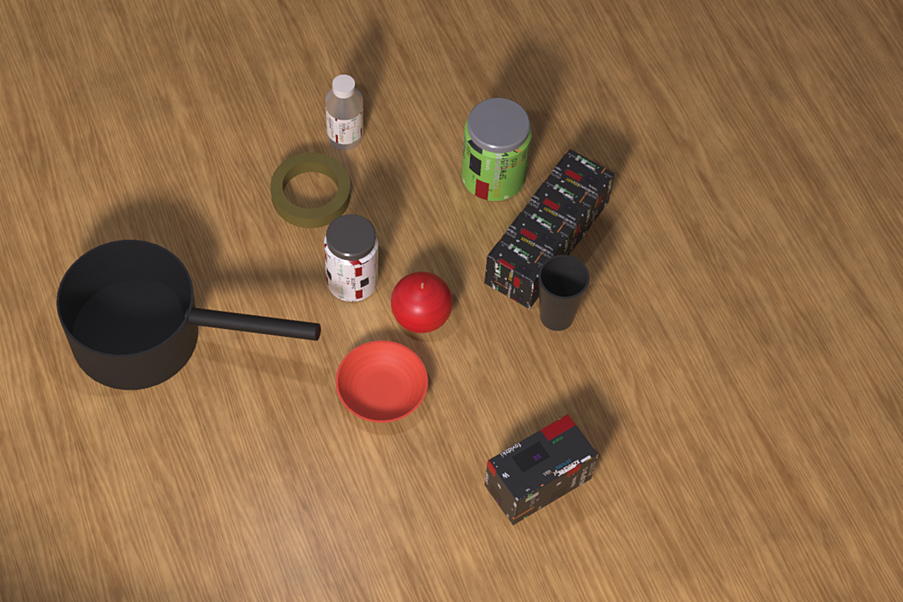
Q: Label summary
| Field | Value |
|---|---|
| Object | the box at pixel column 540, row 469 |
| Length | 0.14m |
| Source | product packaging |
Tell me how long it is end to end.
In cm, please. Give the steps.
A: Real size = 14.0 cm (from the question)
Answer: 14.0 cm
